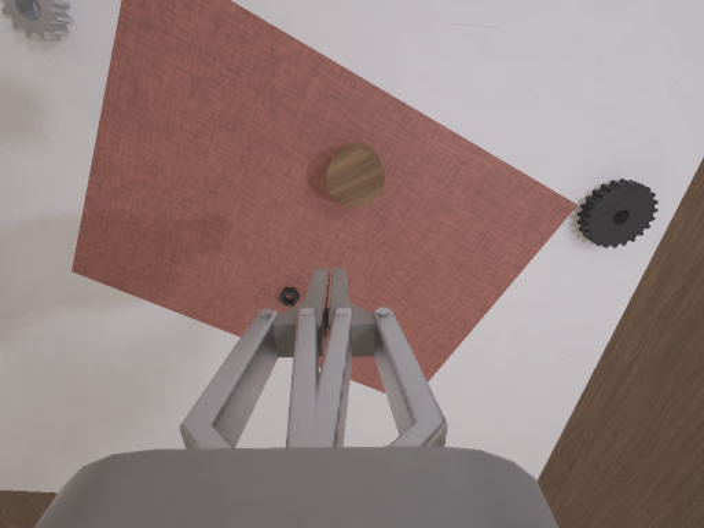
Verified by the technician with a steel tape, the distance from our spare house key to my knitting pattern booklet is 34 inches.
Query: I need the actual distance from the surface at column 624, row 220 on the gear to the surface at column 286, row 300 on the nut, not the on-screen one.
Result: 12 inches
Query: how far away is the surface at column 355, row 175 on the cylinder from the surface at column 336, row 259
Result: 4 inches
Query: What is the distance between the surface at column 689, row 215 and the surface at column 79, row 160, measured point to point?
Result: 55 inches
